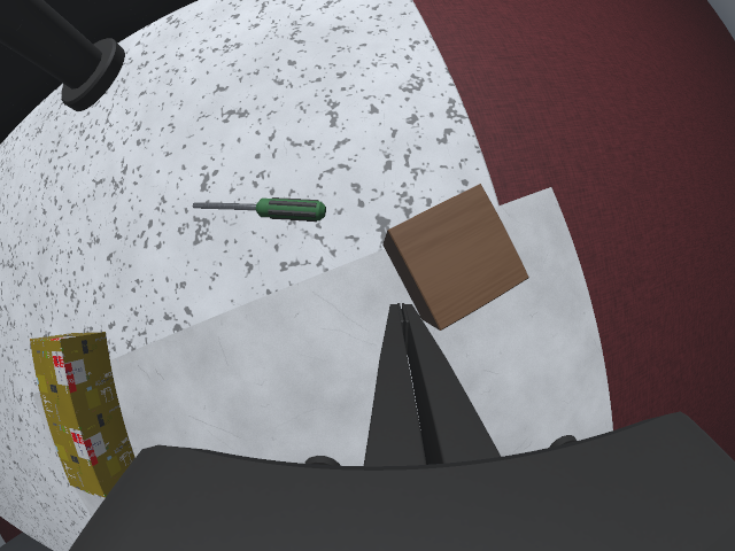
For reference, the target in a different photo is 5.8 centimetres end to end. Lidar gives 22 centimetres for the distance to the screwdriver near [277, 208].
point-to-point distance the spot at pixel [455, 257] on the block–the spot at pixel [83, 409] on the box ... 32.2 centimetres
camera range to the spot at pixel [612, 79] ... 96.3 centimetres
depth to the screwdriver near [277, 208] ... 22 centimetres
